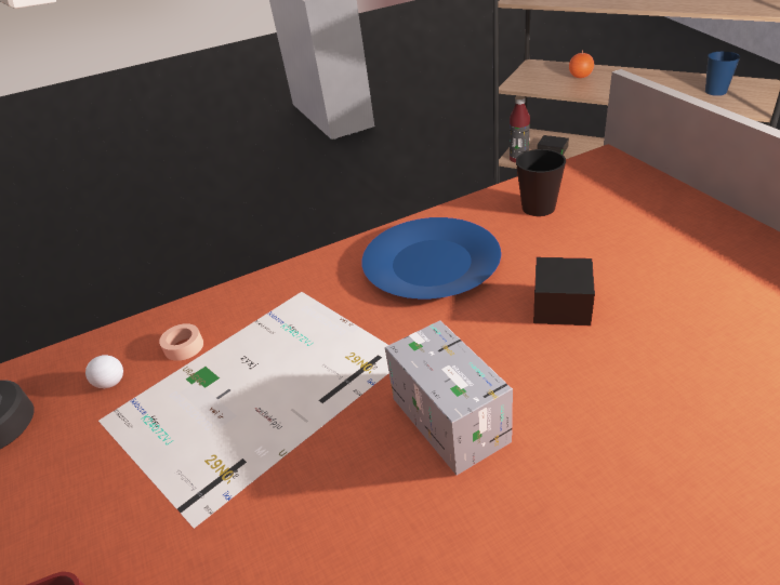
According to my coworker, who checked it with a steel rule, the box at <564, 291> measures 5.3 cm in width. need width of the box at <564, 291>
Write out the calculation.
Actual size = 5.3 cm, as given
No estimate is needed, so the answer is 5.3 cm.
